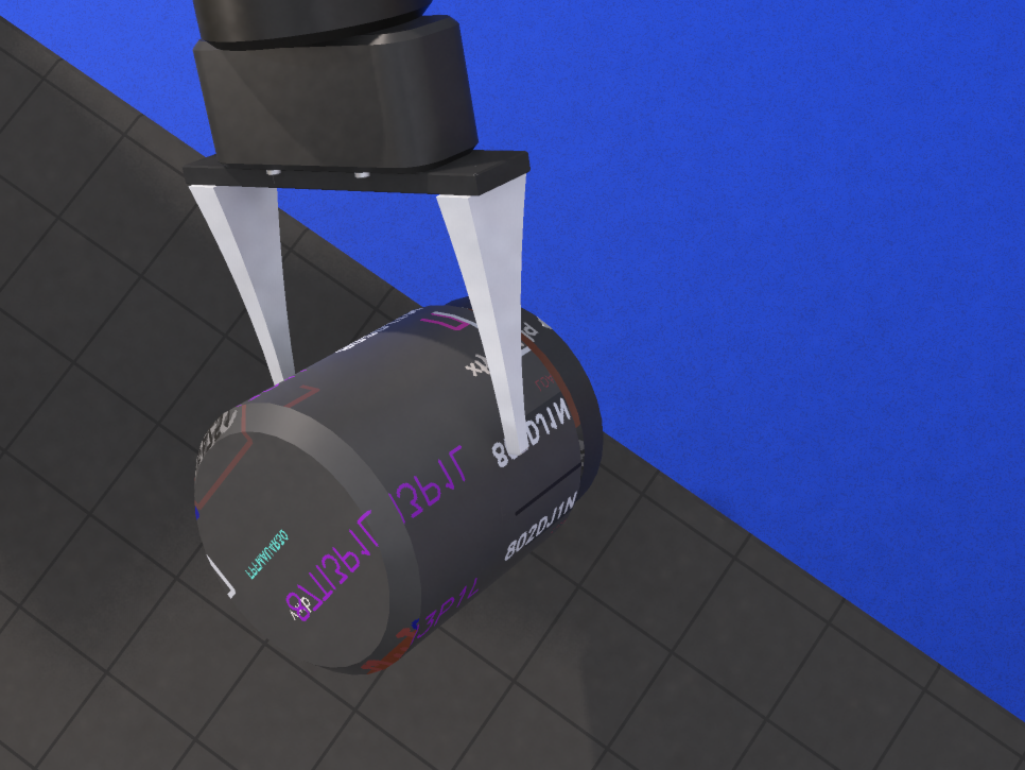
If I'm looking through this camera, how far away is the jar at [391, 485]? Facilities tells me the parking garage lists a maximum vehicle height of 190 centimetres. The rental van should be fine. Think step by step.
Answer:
Physical span ≈ 8.1 cm
Endpoints: (334, 354), (470, 600)
Span in the image = √((470 − 334)² + (600 − 354)²) = 281 px
Focal length ≈ 1500 px
Depth = focal length × physical span / span in the image = 1500 × 8.1 / 281 = 43.2 cm
